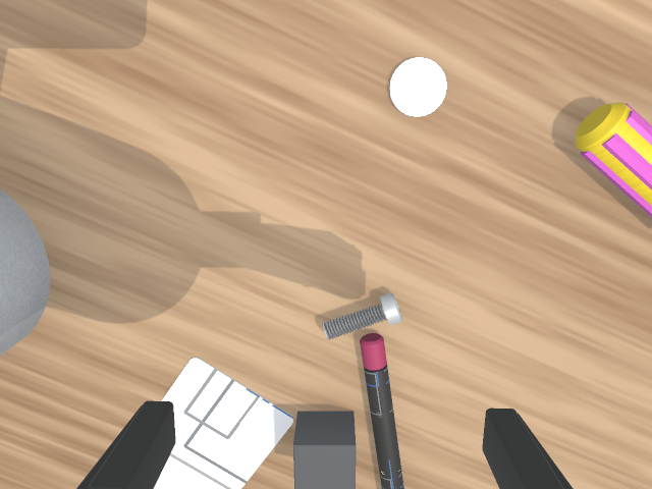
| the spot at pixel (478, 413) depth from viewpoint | 22.9 cm |
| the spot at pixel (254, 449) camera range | 23.5 cm |
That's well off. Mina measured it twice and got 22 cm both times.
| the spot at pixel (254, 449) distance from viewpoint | 22 cm |
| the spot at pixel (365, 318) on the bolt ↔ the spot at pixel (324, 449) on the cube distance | 5.1 cm |
